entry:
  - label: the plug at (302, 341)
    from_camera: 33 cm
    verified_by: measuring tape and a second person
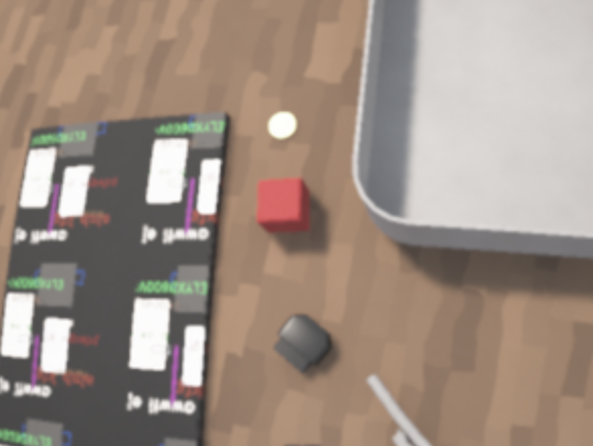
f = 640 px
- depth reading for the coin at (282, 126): 37.6 cm.
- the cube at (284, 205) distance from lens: 33.8 cm.
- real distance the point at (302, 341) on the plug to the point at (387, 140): 12.3 cm.
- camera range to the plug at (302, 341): 33 cm.
